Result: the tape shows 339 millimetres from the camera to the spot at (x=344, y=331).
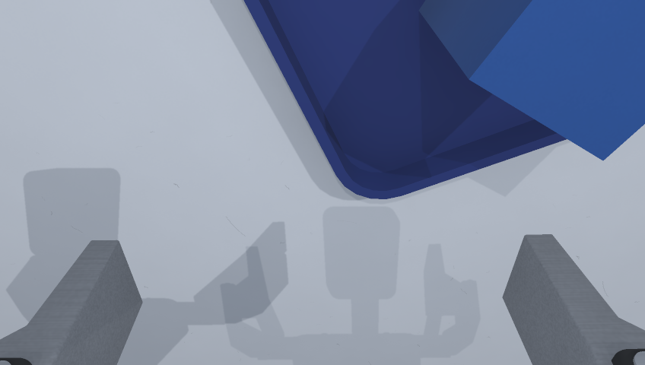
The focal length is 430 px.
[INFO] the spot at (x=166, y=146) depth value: 239 millimetres
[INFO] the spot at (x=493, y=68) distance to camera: 126 millimetres
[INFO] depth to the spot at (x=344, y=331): 339 millimetres
